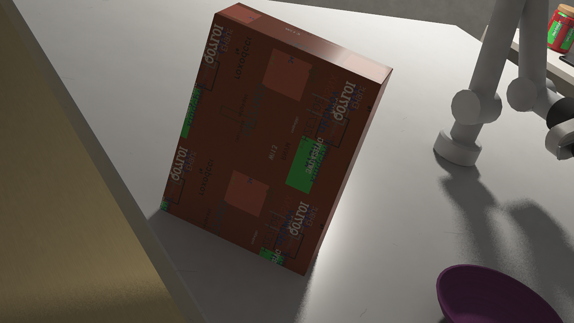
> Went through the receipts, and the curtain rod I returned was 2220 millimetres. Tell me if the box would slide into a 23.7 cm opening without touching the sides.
Yes.
